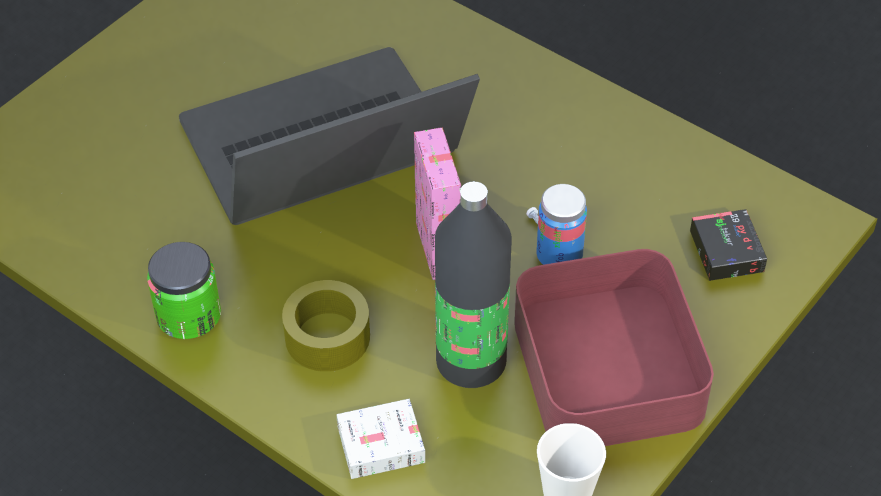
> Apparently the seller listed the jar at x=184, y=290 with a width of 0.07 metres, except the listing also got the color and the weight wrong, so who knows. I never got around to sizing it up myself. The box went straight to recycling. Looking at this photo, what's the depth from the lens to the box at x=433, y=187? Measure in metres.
Approx. 2.04 metres
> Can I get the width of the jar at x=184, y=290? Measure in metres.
Approx. 0.08 metres
